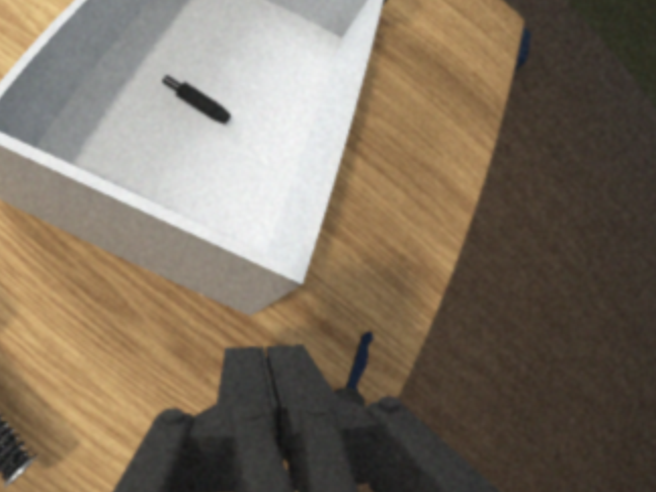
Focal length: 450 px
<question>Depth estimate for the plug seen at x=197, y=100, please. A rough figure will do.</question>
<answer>22cm</answer>
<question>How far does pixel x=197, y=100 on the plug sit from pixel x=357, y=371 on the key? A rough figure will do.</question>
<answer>16cm</answer>
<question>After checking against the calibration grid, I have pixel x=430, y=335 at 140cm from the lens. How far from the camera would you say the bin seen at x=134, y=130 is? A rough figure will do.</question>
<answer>20cm</answer>
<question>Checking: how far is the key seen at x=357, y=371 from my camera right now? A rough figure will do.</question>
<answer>21cm</answer>
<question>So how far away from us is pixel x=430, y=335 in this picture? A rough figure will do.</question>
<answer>140cm</answer>
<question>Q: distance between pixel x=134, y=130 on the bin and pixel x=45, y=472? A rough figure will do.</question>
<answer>17cm</answer>
